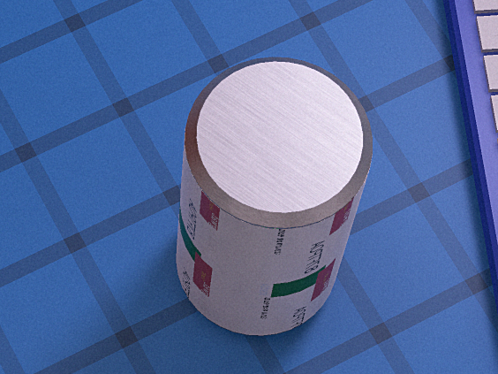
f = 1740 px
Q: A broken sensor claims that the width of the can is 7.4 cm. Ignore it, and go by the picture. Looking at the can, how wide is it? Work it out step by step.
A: Depth ≈ 62.2 cm
Edges: (181, 190), (358, 203)
Size in the image = √((358 - 181)² + (203 - 190)²) = 177 px
Real size = depth · size in the image / focal length = 62.2 · 177 / 1740 = 6.3 cm
